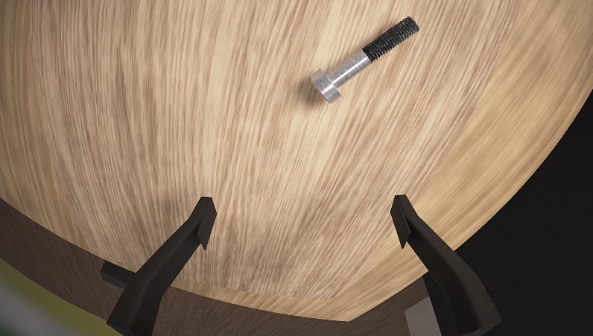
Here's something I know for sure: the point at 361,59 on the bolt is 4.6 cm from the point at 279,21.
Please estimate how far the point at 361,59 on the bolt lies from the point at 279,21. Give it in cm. 4.6 cm
